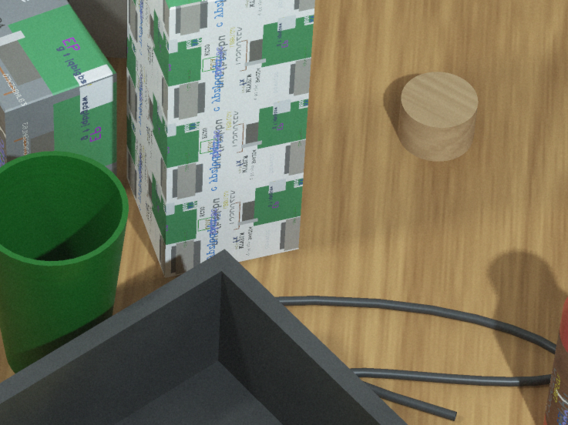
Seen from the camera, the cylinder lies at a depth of 1.64 m.
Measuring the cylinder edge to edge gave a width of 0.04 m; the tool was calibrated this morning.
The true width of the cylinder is 0.04 m.
